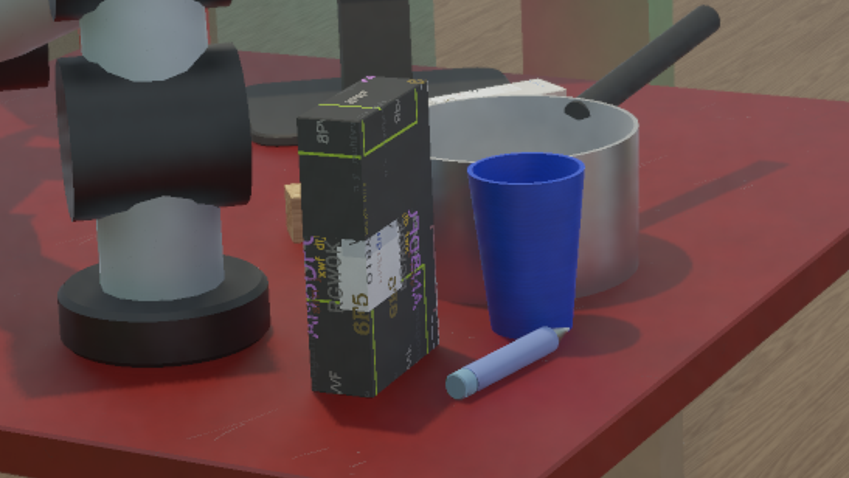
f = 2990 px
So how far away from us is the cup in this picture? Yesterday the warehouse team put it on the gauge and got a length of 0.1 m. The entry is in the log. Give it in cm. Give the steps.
Real span = 10.0 cm, as given
Edge pixels: (523, 152), (548, 326)
Apparent span = √((548 - 523)² + (326 - 152)²) = 176 px
Depth = focal length · real span / apparent span = 2990 · 10.0 / 176 = 169.9 cm
